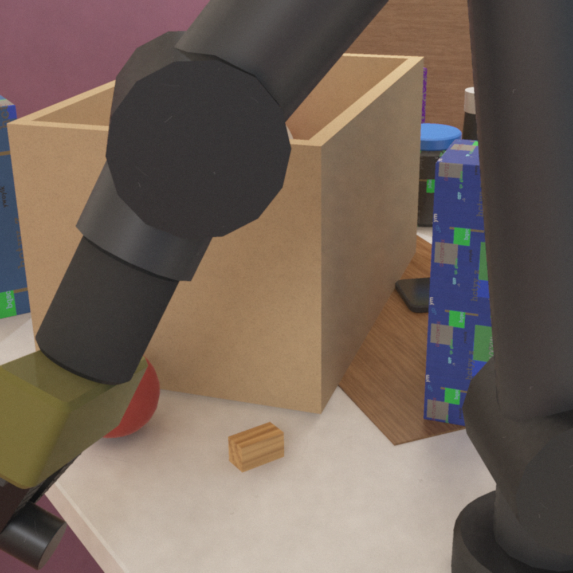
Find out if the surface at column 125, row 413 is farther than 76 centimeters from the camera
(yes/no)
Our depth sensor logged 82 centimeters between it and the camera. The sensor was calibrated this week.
yes
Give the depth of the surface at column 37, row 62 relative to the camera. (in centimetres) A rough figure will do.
151 centimeters
